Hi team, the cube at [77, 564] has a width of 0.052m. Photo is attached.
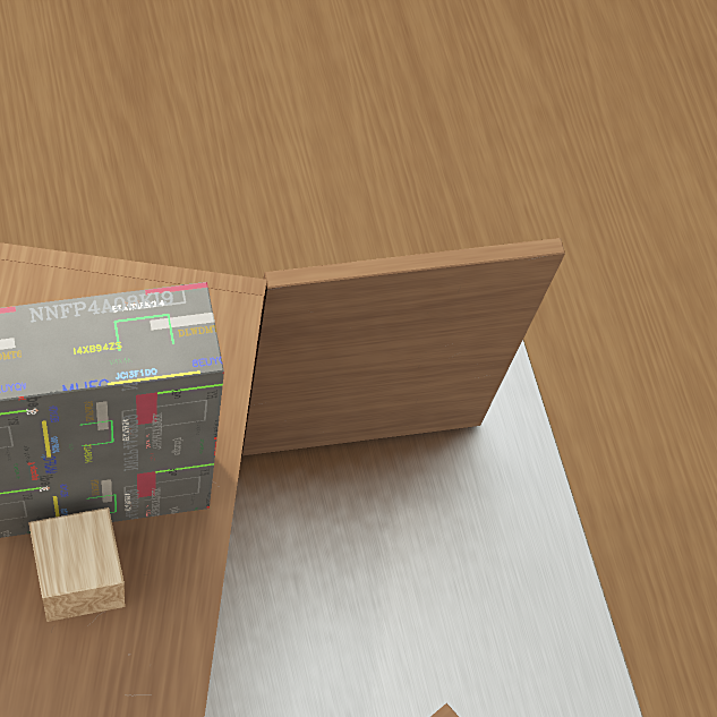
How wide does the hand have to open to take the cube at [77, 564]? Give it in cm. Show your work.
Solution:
Actual size = 5.2 cm (your figure)
No estimate is needed, so the answer is 5.2 cm.
